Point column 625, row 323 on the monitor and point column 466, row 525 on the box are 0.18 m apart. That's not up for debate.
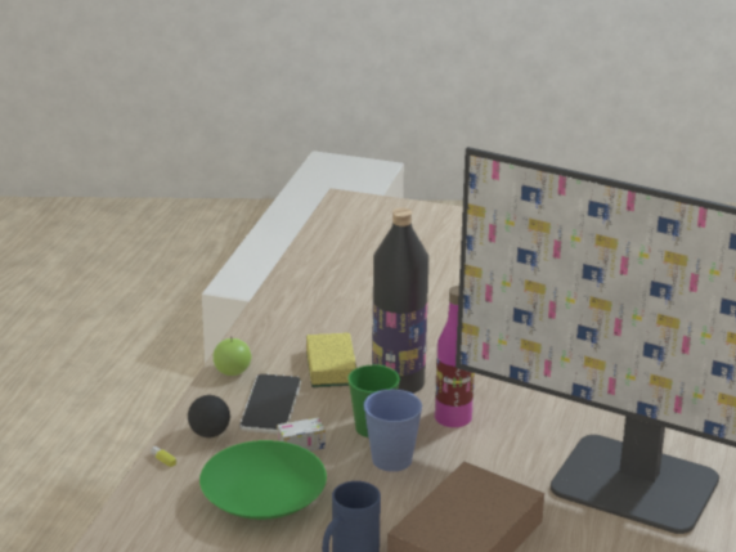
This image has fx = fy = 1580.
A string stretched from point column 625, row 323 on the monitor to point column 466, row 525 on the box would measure 0.18 m.
